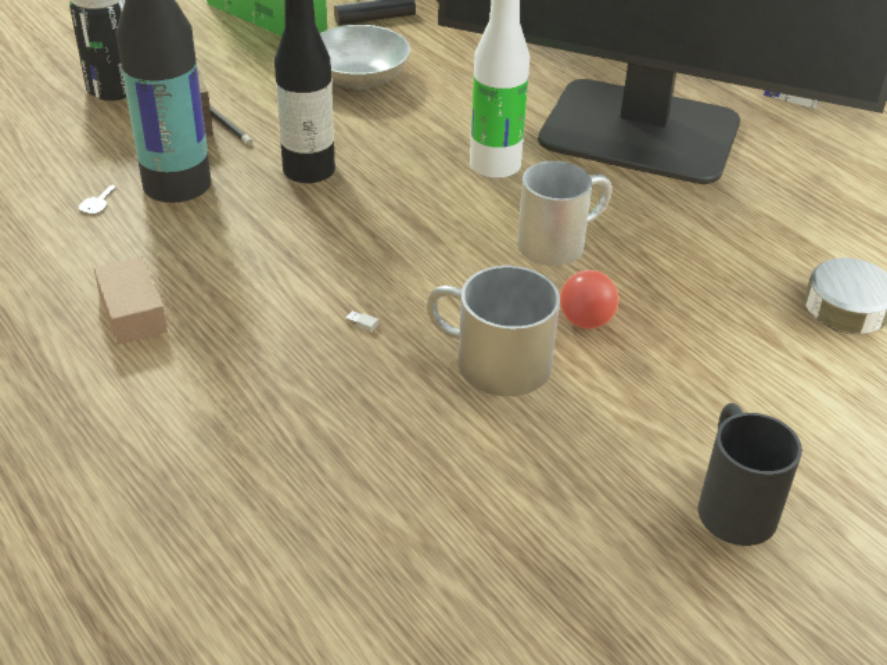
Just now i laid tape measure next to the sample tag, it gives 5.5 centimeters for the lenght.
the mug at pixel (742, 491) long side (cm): 10.7
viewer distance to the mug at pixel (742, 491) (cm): 90.8
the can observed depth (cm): 113.6
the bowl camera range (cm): 152.3
